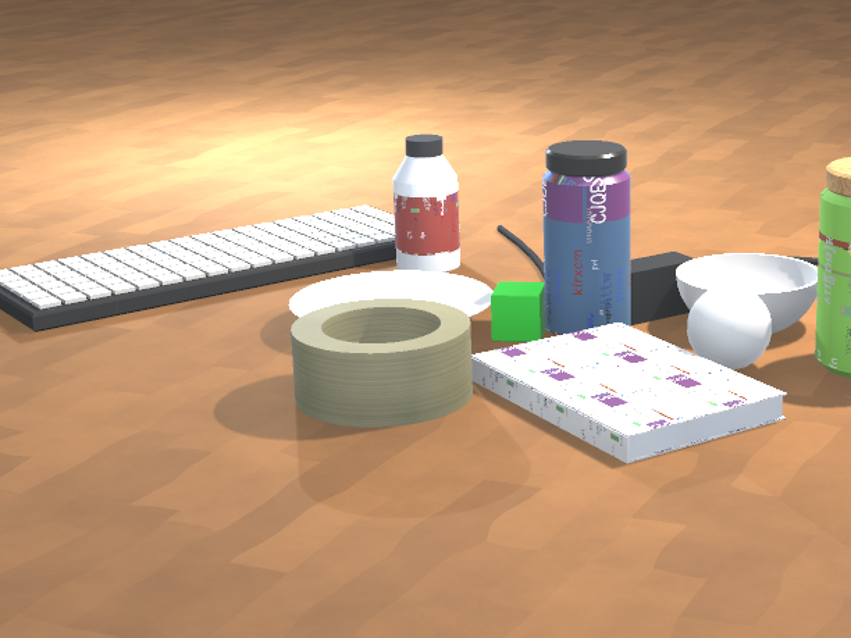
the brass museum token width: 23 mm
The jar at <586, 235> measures 59 mm across.
